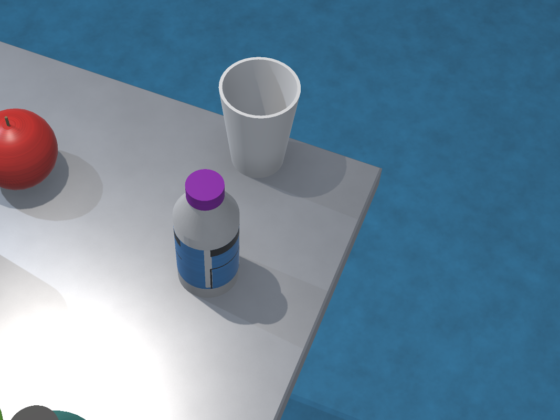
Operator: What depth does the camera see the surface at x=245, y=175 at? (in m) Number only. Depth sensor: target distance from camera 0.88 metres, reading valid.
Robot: 0.88
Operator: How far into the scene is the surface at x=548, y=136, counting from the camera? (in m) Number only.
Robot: 2.076
